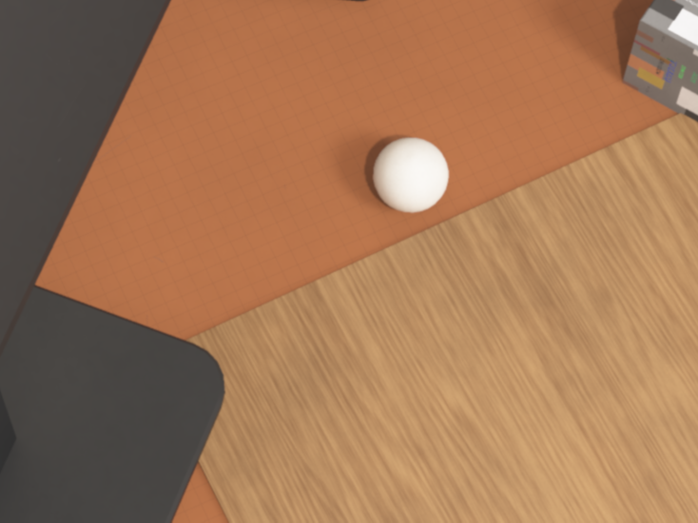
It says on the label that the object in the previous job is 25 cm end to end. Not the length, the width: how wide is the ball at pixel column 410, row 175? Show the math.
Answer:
Depth ≈ 118.7 cm
Endpoints: (374, 174), (447, 174)
Size in the image = 447 - 374 = 73 px
Focal length ≈ 2230 px
Actual size = depth · size in the image / focal length = 118.7 · 73 / 2230 = 3.9 cm
